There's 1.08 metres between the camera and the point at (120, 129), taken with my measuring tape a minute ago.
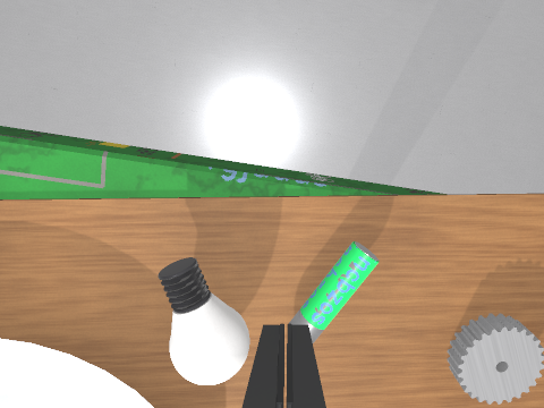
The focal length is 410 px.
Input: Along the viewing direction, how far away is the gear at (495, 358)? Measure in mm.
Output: 186
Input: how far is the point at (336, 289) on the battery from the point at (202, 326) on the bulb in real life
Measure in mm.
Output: 58
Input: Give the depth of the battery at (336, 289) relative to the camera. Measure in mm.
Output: 175
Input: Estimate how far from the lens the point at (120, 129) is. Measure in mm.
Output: 1080
